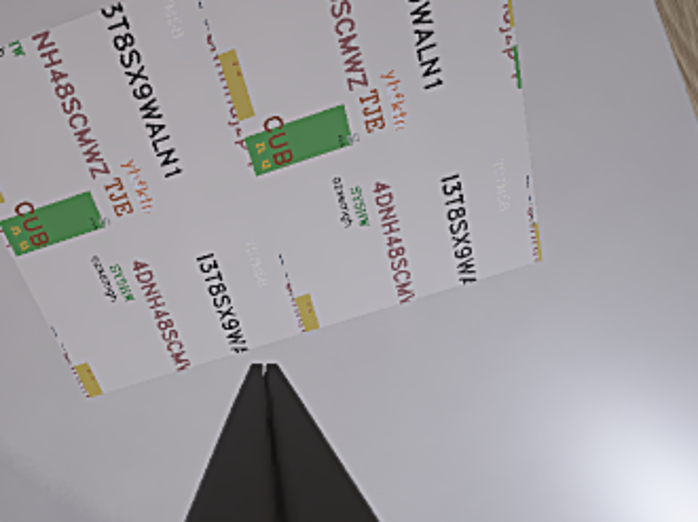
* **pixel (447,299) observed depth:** 0.392 m
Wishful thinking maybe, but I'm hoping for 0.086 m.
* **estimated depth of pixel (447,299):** 0.392 m
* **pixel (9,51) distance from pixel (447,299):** 0.285 m
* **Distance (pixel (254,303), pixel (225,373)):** 0.053 m
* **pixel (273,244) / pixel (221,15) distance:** 0.126 m
